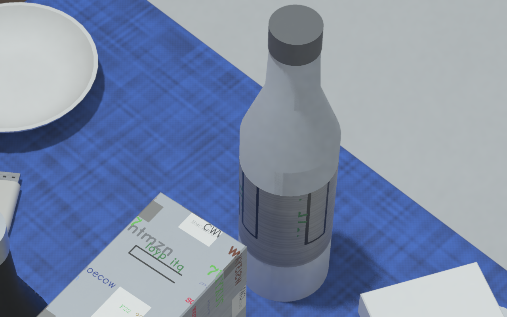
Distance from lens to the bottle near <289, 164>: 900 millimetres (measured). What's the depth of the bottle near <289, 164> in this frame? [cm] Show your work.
Depth = 90.0 cm (given)
There's nothing to calculate: the depth is 90.0 cm.
